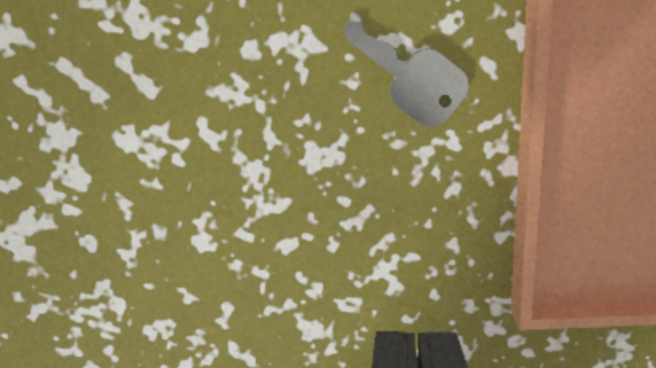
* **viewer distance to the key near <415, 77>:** 6 inches
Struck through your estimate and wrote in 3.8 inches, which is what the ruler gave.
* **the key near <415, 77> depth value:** 3.8 inches
